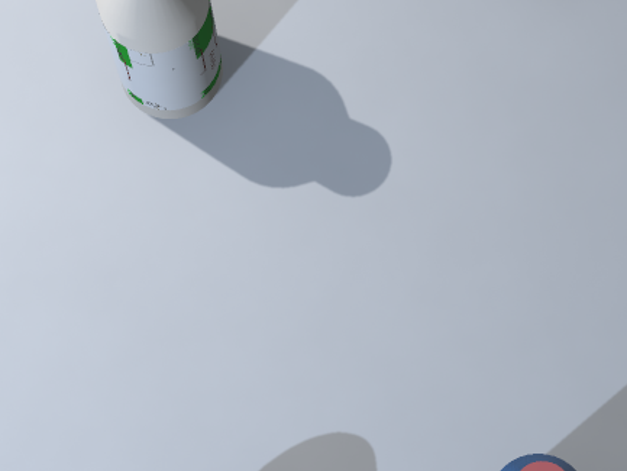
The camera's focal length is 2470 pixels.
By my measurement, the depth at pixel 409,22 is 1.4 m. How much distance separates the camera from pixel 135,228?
1.37 m
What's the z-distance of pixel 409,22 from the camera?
1.4 m
